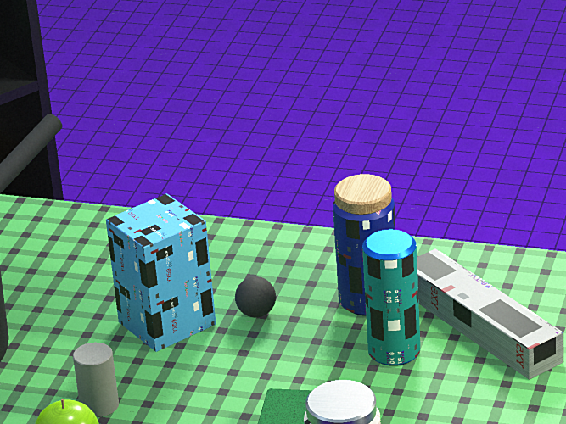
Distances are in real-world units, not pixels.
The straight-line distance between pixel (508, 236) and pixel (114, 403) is 1.87 metres.
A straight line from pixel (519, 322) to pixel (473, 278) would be 0.09 metres long.
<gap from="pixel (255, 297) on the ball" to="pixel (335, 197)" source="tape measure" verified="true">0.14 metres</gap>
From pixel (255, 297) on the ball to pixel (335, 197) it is 0.14 metres.
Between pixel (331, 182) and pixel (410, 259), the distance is 2.04 metres.
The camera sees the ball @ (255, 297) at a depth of 2.42 metres.
